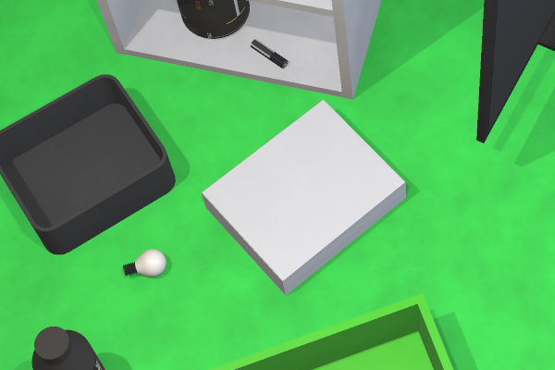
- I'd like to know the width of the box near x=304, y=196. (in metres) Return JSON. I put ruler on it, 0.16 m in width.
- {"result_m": 0.16}
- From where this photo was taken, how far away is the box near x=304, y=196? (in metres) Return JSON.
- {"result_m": 1.41}
